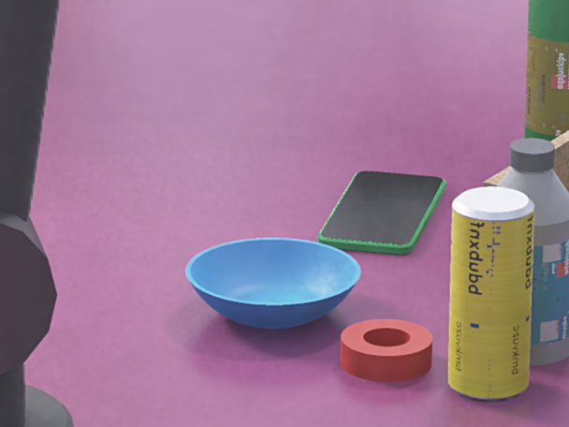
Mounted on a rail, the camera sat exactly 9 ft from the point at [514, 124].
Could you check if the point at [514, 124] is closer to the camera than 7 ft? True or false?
false
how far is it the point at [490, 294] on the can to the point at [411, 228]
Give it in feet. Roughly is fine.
1 ft
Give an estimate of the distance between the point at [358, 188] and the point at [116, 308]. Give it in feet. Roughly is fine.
1 ft
